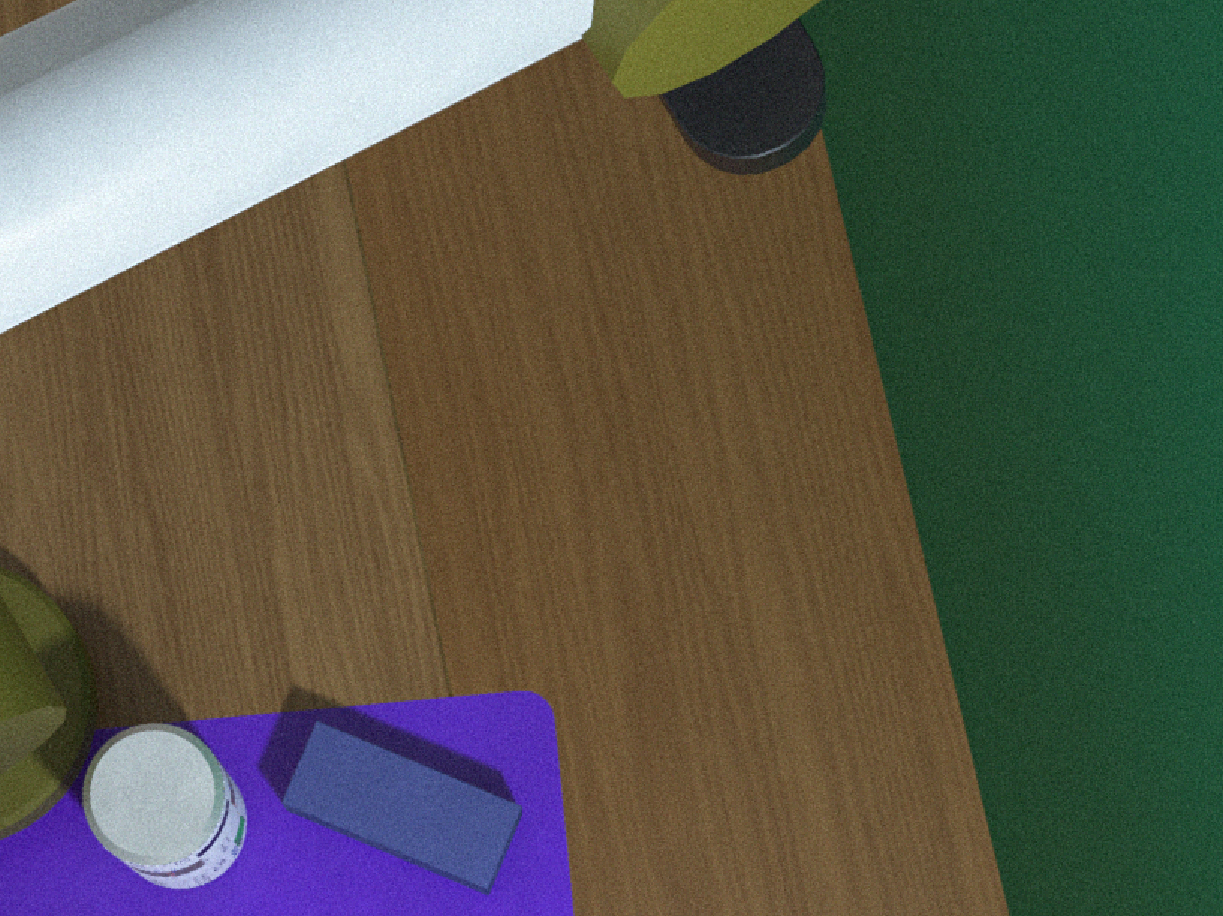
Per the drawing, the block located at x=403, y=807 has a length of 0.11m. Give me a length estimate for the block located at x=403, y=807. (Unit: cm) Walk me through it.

Real size = 11.0 cm (as stated)
There's nothing to calculate: the length is 11.0 cm.
